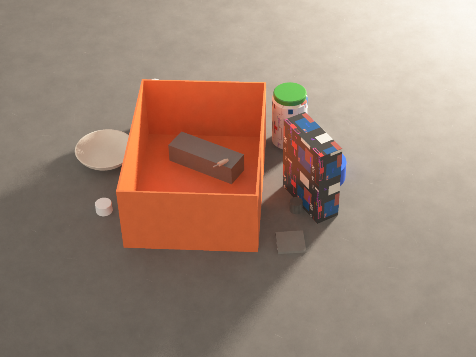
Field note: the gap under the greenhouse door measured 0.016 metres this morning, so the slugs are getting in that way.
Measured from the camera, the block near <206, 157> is 2.4 metres away.
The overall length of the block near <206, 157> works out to 0.2 metres.
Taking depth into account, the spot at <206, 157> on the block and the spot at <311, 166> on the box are 0.3 metres apart.
